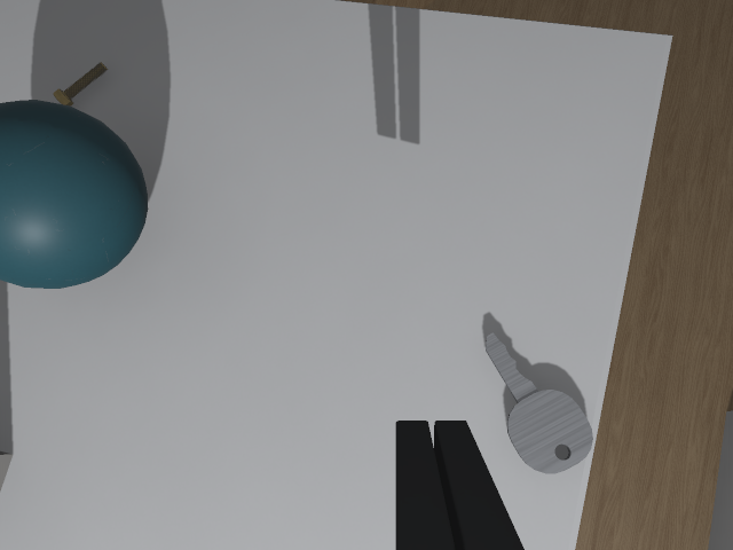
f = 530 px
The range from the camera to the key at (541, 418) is 141 mm.
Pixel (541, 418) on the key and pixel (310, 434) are 65 mm apart.
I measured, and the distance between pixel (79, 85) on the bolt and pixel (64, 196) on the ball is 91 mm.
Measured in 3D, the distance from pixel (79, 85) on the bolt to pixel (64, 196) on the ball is 91 mm.
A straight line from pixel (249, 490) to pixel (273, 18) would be 169 mm long.
